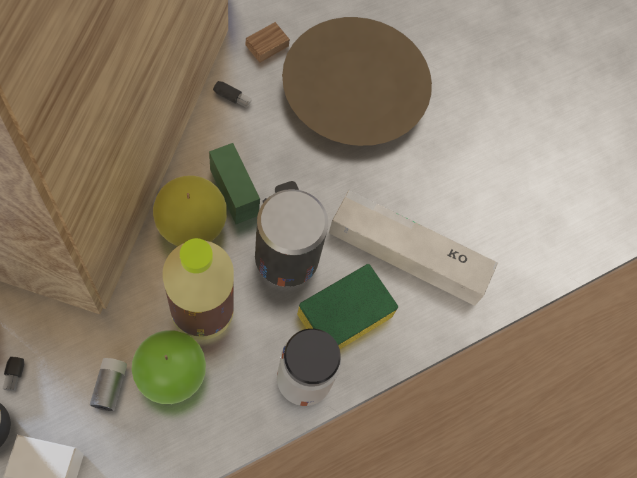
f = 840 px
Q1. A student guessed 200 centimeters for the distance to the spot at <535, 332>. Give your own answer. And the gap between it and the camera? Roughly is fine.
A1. 163 centimeters.

